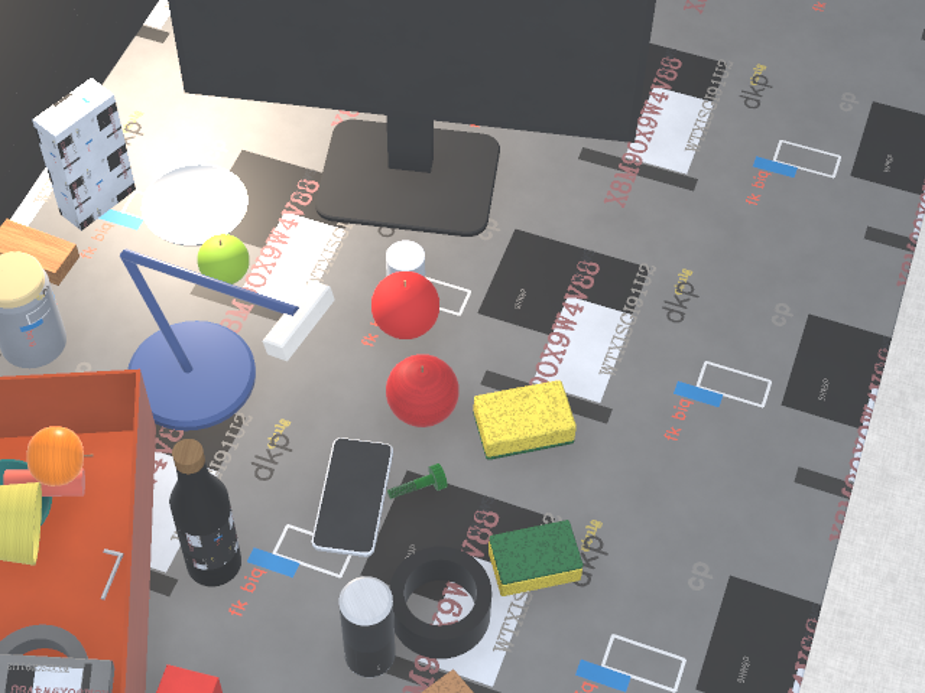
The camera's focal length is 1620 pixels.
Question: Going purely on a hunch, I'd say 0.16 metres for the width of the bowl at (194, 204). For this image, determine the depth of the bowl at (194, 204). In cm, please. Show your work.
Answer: Actual size ≈ 12.9 cm
Edge pixels: (142, 205), (246, 205)
Apparent size = 246 − 142 = 104 px
Depth = focal length × actual size ÷ apparent size = 1620 × 12.9 ÷ 104 = 200.9 cm
